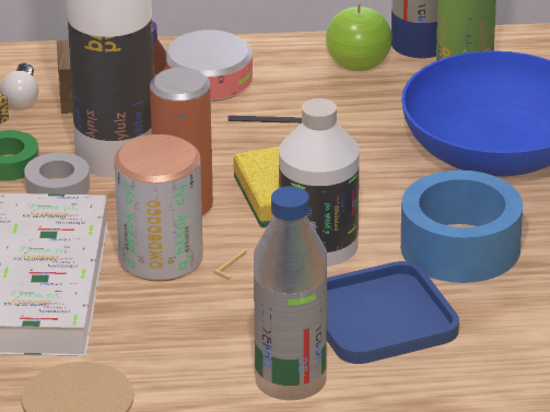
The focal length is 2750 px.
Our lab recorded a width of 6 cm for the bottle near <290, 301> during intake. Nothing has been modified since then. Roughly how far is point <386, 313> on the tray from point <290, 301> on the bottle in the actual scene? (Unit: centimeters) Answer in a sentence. From point <386, 313> on the tray to point <290, 301> on the bottle it is 18 cm.
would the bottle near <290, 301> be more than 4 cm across yes
